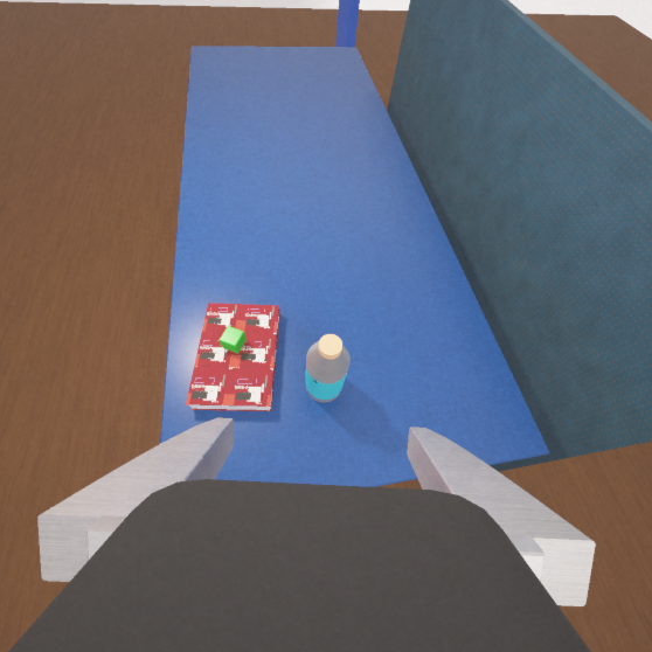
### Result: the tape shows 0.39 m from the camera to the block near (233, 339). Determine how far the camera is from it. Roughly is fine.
0.39 m.

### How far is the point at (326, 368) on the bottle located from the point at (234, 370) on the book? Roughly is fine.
Approximately 0.13 m.

